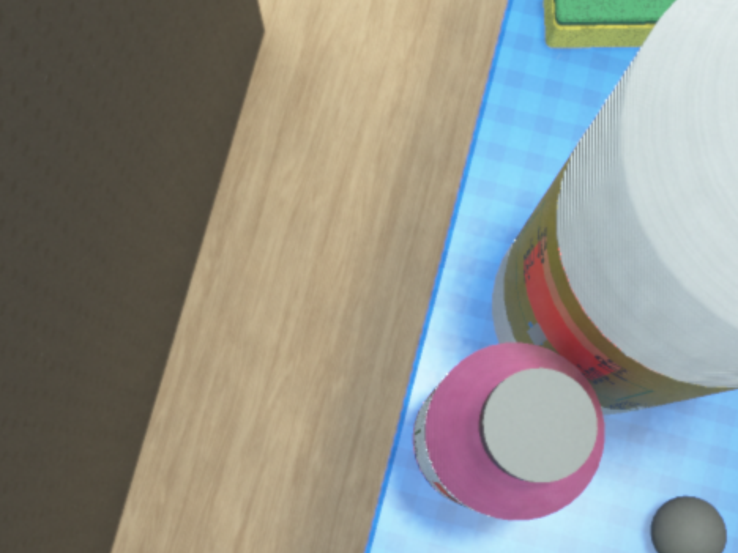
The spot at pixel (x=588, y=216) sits 261 millimeters from the camera.
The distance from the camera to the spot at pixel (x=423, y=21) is 1384 millimeters.
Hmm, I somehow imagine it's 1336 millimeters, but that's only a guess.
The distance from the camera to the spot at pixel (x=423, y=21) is 1384 millimeters.
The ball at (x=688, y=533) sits 412 millimeters from the camera.
